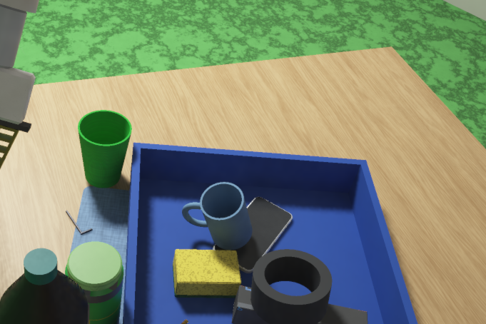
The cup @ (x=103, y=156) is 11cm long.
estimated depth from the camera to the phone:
90cm
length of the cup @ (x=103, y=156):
11cm
